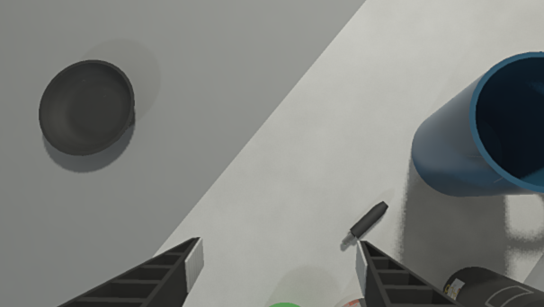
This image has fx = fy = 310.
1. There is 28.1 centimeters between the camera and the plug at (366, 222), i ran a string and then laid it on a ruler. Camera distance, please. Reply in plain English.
The plug at (366, 222) is at a depth of 28.1 centimeters.
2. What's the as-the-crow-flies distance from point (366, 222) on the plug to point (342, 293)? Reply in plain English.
The segment joining point (366, 222) on the plug and point (342, 293) has a length of 7.1 centimeters.
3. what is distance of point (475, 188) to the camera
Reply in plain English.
The depth of point (475, 188) is 21.5 centimeters.
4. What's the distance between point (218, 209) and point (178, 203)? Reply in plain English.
Measured point to point, point (218, 209) and point (178, 203) are 4.3 centimeters apart.
